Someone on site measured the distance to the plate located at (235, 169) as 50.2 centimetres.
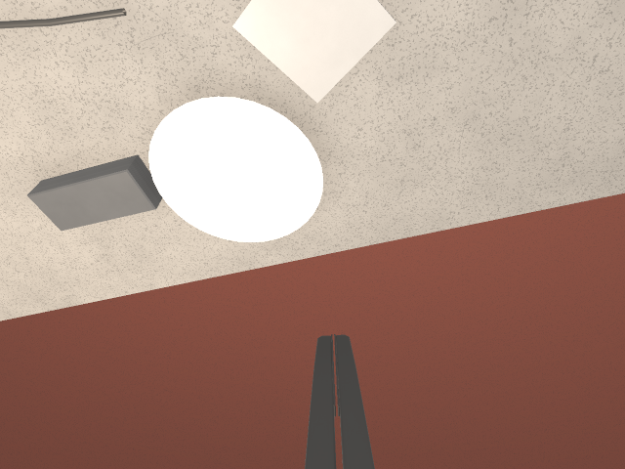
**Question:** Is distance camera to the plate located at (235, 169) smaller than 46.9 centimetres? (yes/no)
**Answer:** no

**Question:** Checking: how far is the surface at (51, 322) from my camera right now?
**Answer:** ~218.4 centimetres

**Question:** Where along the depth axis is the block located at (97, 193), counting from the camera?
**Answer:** ~50.2 centimetres

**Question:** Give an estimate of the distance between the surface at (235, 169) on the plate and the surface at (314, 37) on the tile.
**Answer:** ~18.1 centimetres

